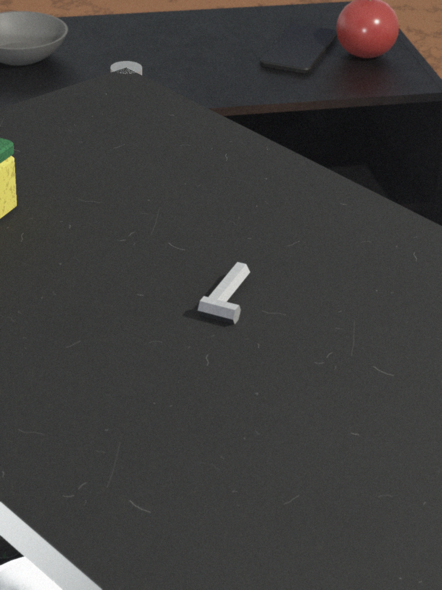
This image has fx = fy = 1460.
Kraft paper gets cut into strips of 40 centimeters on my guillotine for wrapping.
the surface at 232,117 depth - 213 centimeters
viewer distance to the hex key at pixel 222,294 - 56.4 centimeters
